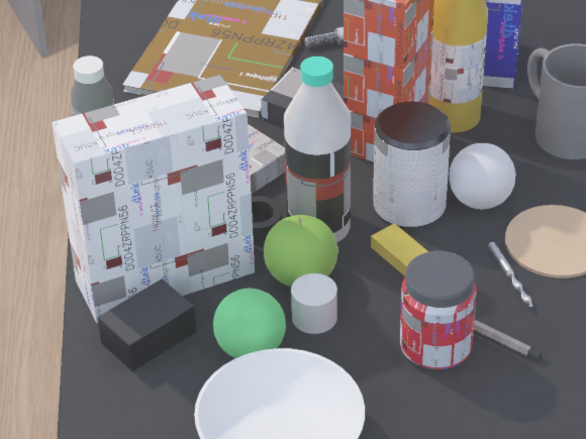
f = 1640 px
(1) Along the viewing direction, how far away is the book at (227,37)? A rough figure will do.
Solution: 1.9 meters
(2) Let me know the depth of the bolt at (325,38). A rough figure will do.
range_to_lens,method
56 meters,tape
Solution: It looks closer to 1.9 meters, so I'd double-check that 56 meters.
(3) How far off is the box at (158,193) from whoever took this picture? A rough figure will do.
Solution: 1.5 meters
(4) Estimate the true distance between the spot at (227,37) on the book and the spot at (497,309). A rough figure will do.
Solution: 0.5 meters
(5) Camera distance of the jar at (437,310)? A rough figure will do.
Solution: 1.5 meters
